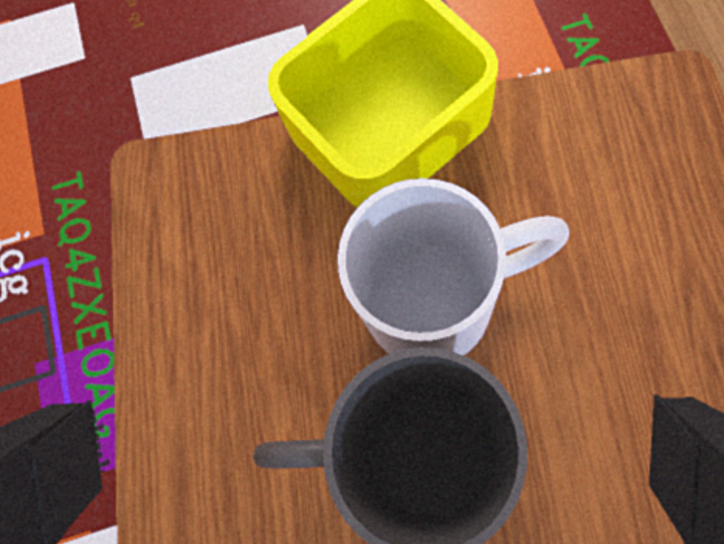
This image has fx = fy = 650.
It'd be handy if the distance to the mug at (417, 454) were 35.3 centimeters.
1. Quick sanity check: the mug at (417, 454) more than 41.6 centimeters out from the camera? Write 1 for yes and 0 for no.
0
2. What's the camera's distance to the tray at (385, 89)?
Somewhere near 37.9 centimeters.
